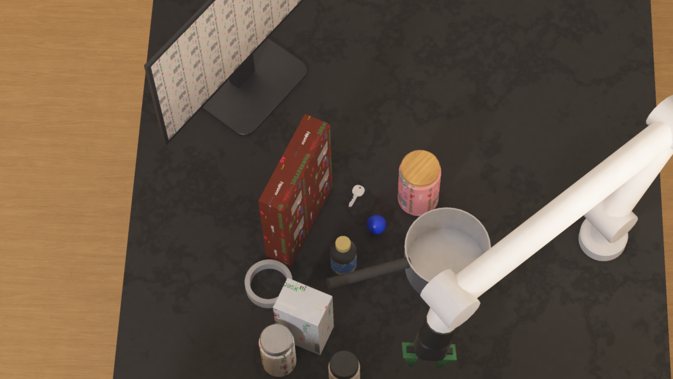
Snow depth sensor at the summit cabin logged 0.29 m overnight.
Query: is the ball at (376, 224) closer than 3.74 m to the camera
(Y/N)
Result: Y
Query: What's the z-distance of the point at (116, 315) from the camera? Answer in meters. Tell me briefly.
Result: About 3.9 m.
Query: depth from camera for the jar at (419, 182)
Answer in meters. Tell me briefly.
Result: 3.1 m or so.
